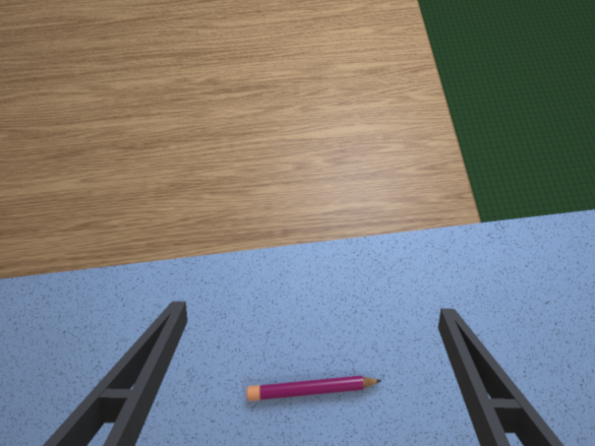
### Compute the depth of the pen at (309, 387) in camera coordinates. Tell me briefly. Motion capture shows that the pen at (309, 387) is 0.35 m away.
The answer is 0.35 m.

